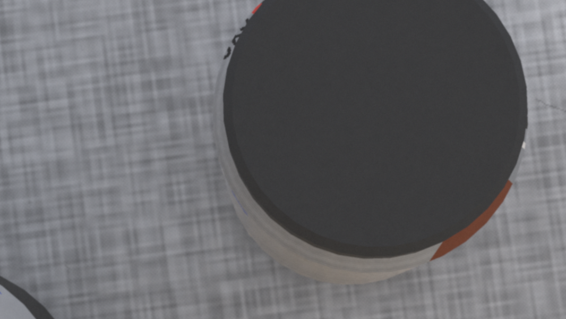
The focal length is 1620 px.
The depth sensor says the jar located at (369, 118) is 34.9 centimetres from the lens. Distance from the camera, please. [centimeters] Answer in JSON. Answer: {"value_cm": 34.9}
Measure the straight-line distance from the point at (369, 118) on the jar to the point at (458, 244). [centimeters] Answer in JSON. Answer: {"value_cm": 3.9}
